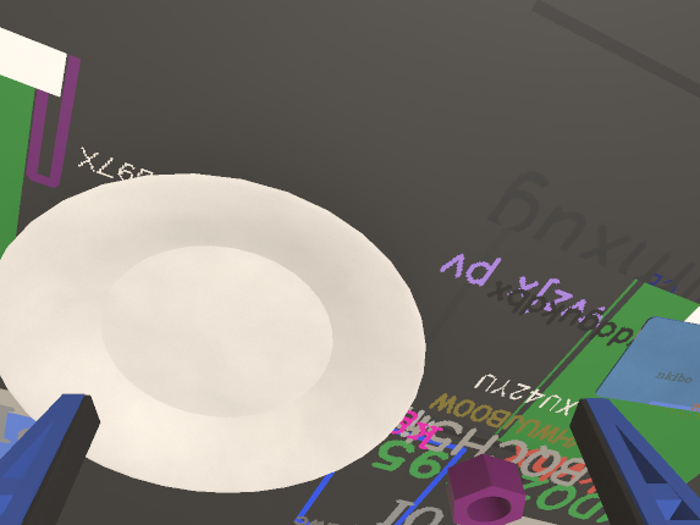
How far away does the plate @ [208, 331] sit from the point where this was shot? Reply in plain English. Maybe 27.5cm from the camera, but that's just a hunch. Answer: Its depth is about 24.6cm.
